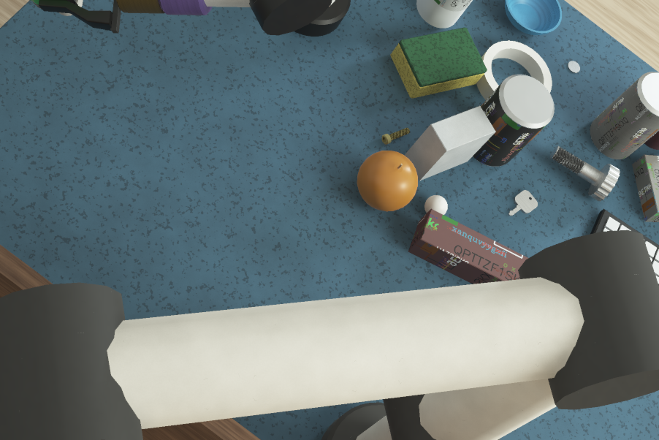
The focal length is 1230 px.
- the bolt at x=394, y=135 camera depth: 1510 millimetres
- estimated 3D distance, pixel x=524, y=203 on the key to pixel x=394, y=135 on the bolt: 186 millimetres
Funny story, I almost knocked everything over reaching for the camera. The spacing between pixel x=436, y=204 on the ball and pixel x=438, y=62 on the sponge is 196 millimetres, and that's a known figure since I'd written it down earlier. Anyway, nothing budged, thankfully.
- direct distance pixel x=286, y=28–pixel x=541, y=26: 586 millimetres
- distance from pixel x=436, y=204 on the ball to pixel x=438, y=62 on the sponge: 196 millimetres
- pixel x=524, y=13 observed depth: 1675 millimetres
